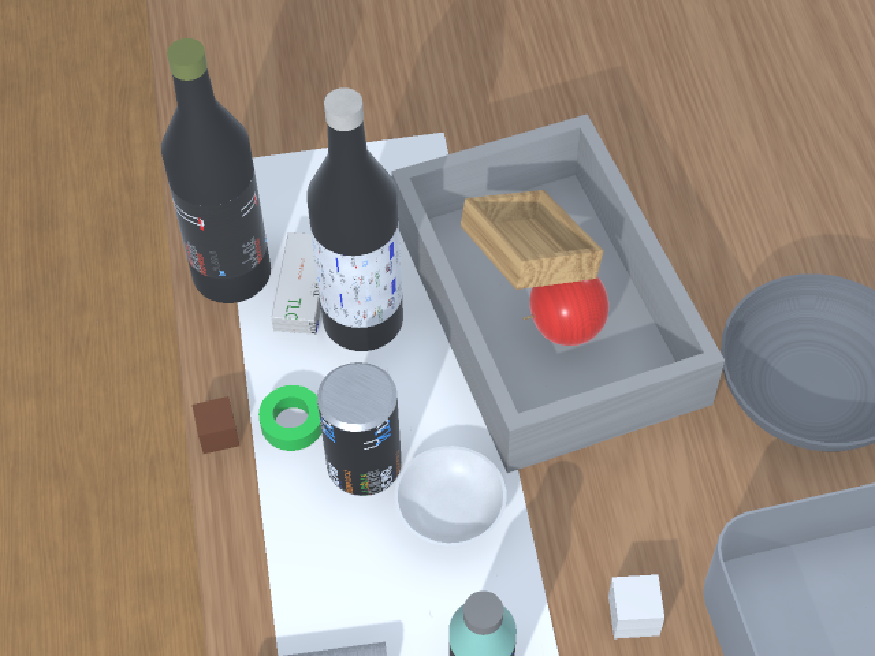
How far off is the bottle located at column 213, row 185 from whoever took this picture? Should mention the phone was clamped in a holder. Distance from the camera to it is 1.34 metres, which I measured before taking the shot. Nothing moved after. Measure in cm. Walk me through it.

Distance from the camera = 134.0 cm (as stated)
So the depth is 134.0 cm.
